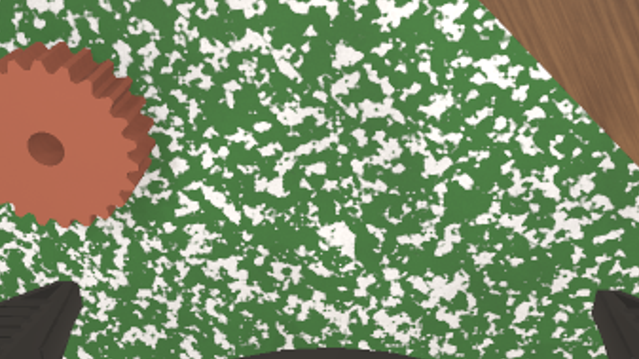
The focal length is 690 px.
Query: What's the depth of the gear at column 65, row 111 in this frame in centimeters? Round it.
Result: About 19 centimetres from the camera.
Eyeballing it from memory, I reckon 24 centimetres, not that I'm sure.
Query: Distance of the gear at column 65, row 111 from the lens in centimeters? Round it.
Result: Looks like 19 centimetres.
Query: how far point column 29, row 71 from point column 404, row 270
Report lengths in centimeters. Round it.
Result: About 13 centimetres, straight-line.
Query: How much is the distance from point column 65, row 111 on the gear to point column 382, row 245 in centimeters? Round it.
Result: roughly 10 centimetres
